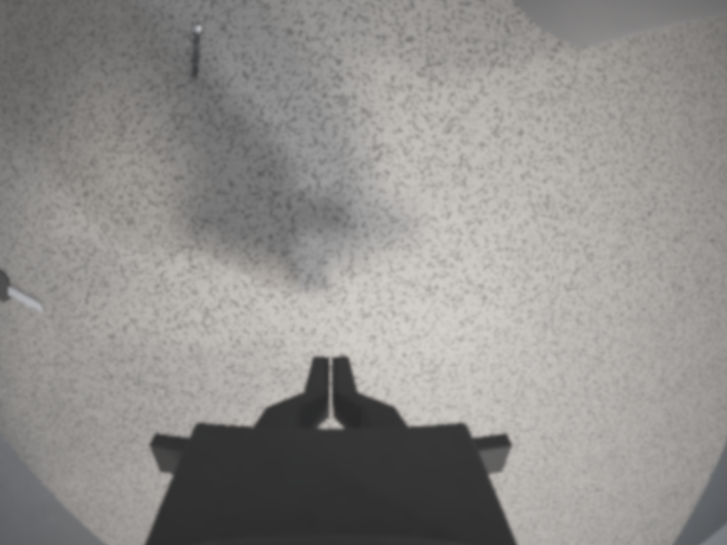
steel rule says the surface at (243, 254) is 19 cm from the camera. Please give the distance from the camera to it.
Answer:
19 cm
